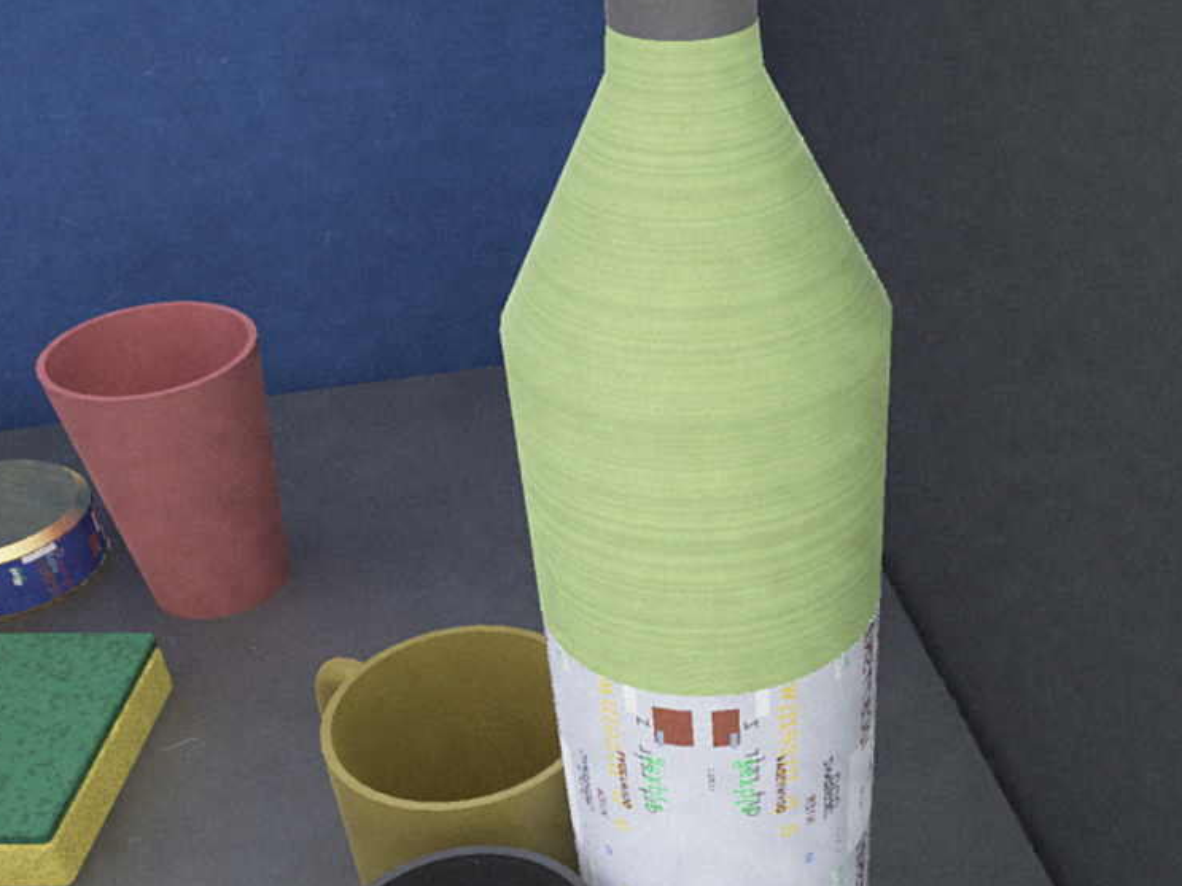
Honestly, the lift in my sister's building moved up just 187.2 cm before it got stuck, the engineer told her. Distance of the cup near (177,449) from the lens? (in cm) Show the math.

Physical span ≈ 13.1 cm
Endpoints: (140, 305), (183, 616)
Apparent span = √((183 - 140)² + (616 - 305)²) = 314 px
Focal length ≈ 1420 px
Depth = focal length · physical span / apparent span = 1420 · 13.1 / 314 = 59.2 cm
